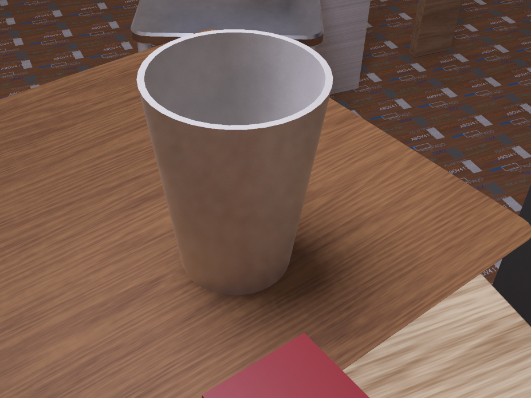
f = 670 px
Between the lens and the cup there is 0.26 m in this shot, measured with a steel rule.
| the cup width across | 0.069 m |
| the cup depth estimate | 0.26 m |
